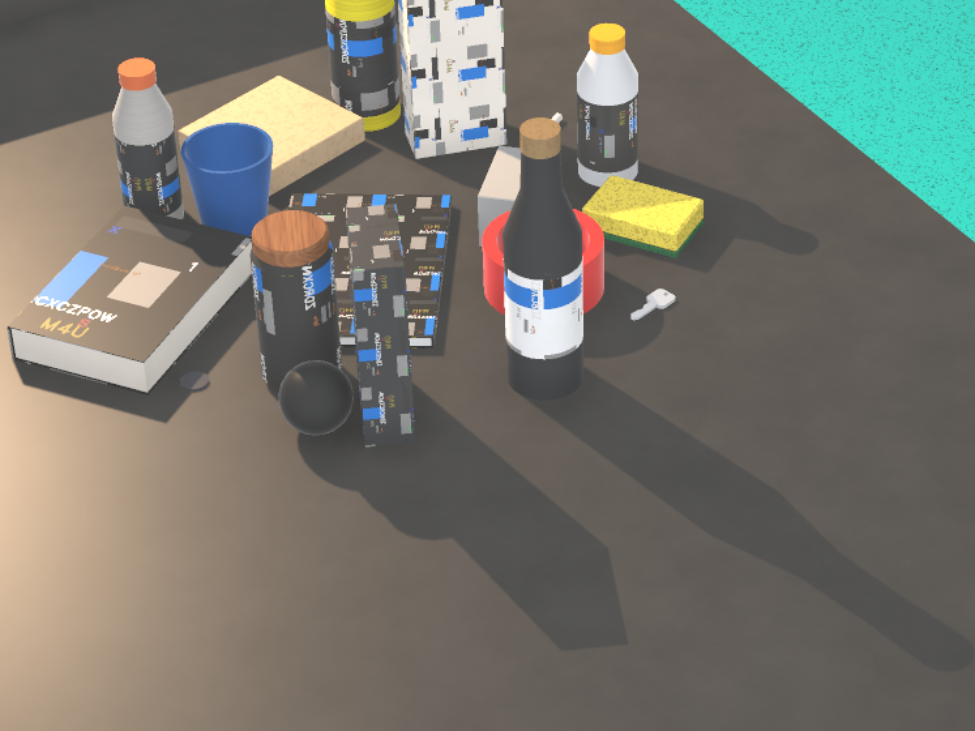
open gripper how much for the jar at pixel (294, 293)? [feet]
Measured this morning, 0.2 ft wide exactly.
0.2 ft

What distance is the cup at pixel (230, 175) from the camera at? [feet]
Approx. 7.2 ft

